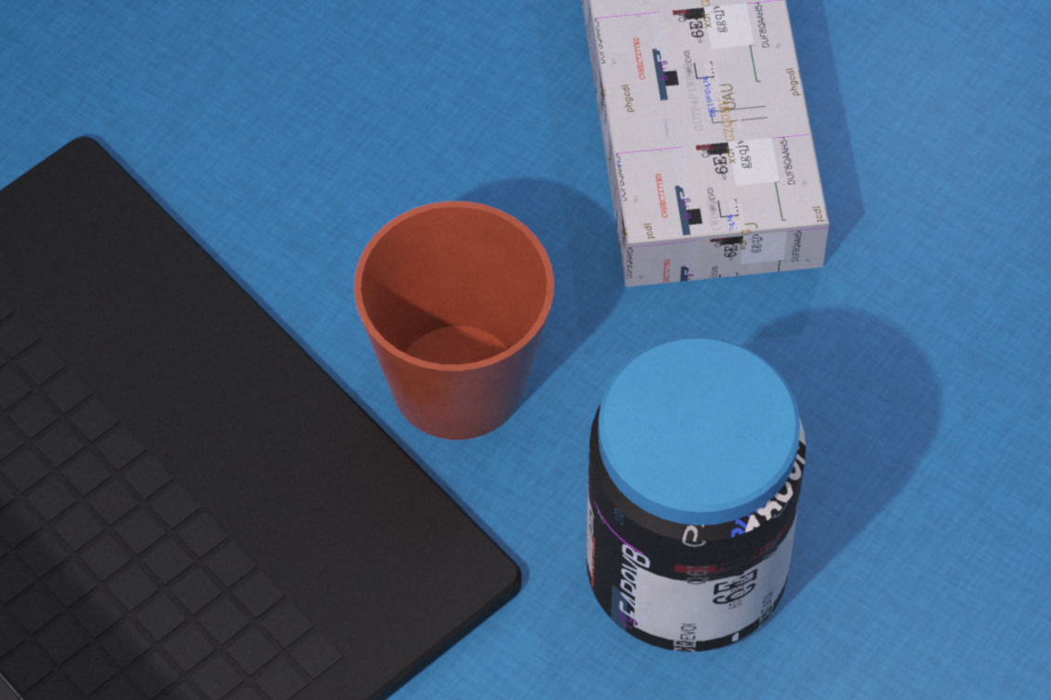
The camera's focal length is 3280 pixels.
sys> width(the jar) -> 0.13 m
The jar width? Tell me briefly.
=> Using the given value, 0.13 m.
